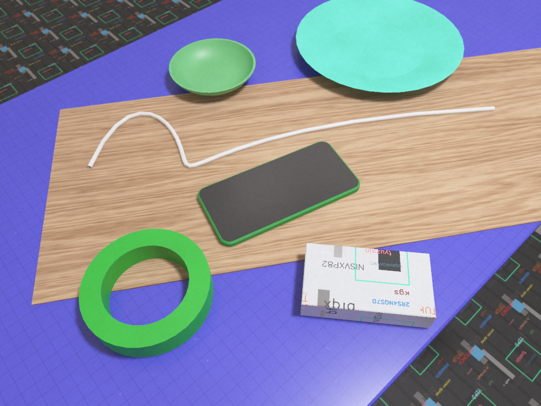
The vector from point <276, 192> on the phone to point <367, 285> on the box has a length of 13.9 centimeters.
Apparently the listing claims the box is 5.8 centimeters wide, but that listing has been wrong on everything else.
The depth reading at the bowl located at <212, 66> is 60.1 centimeters.
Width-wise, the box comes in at 6.4 centimeters.
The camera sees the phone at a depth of 46.9 centimeters.
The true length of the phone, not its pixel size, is 16 centimeters.
